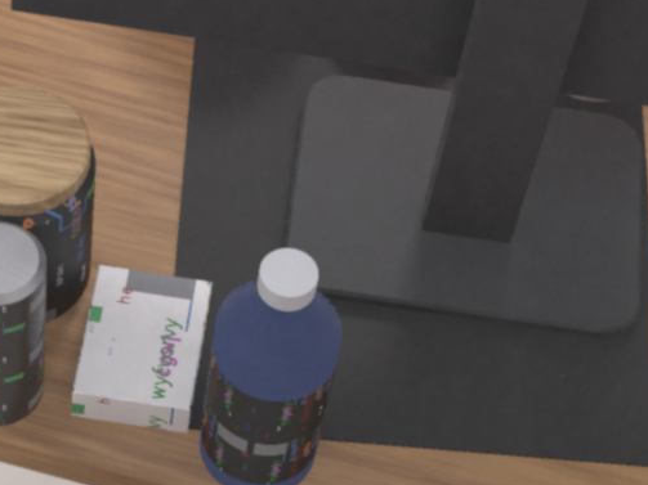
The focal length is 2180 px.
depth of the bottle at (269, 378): 1.131 metres
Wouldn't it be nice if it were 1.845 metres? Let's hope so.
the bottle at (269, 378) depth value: 1.131 metres
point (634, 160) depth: 1.391 metres
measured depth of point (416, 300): 1.309 metres
